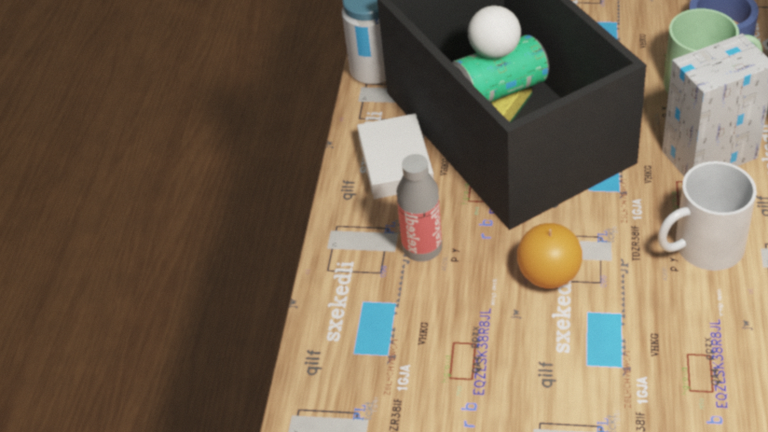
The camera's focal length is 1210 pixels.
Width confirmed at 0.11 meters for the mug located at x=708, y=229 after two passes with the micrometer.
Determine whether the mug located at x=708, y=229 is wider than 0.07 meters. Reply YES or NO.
YES
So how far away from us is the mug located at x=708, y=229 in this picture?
approximately 1.77 meters
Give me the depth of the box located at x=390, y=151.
approximately 1.99 meters
